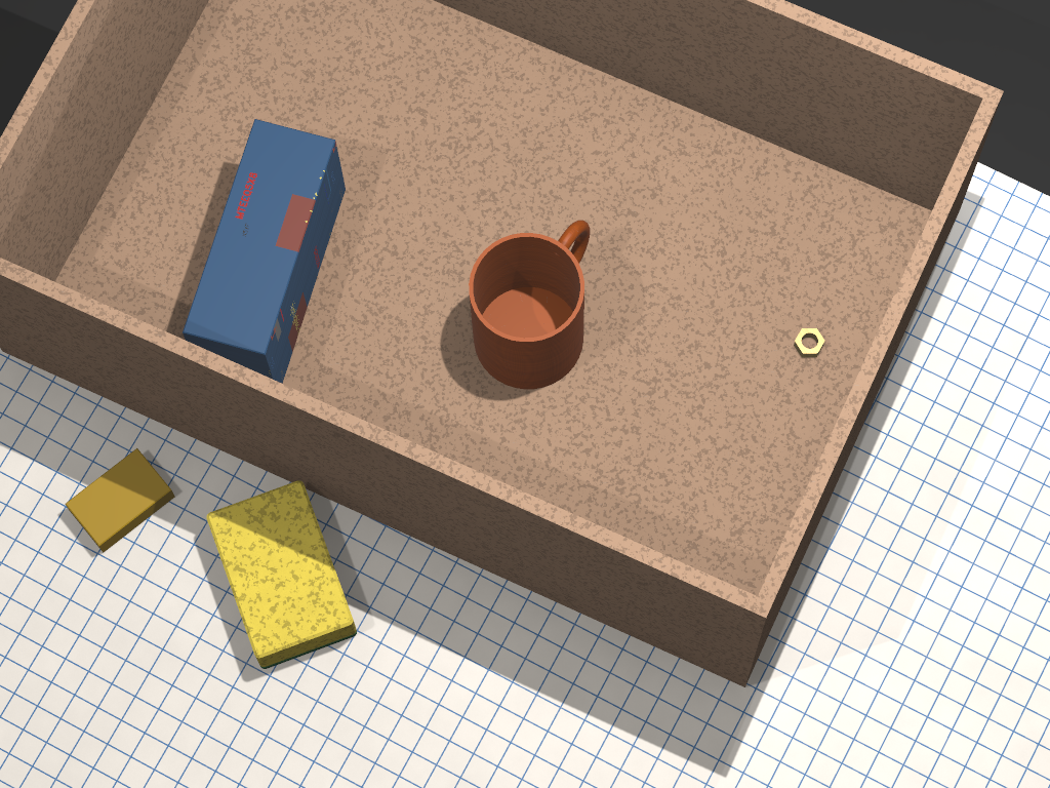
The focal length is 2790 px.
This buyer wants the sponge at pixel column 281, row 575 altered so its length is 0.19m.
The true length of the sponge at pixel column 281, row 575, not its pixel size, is 0.12m.
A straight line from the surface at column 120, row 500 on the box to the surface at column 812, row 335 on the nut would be 0.52m long.
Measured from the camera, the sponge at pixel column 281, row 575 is 1.97m away.
